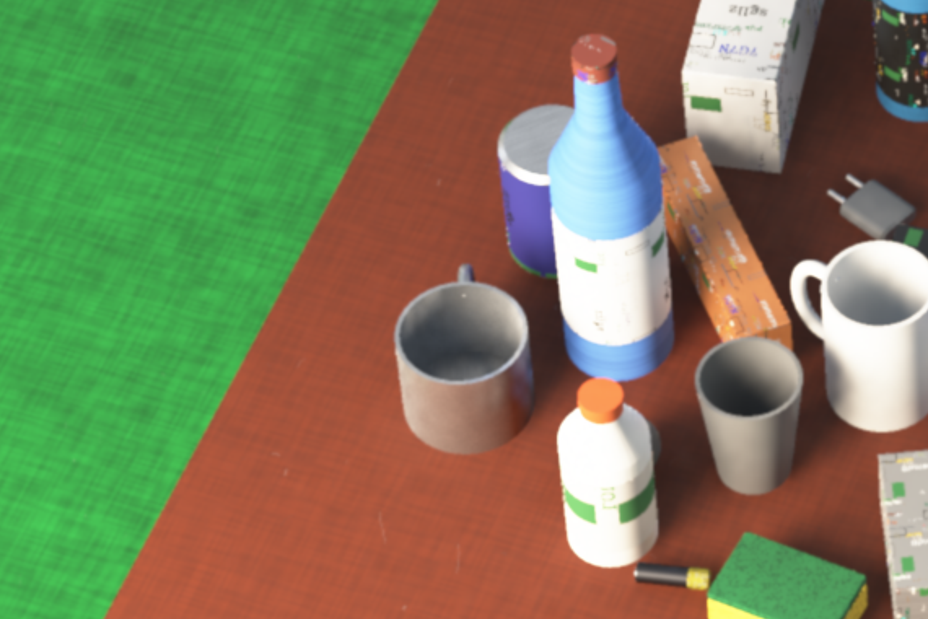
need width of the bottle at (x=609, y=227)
0.08m wide.

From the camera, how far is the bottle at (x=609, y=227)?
Its depth is about 4.16m.

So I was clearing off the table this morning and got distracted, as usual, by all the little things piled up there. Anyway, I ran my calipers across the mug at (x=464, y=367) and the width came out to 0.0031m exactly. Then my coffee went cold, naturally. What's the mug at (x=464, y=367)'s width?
I think there's been a mix-up: it looks like 0.09m, not 0.0031m.

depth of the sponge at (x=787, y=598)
Somewhere near 4.11m.

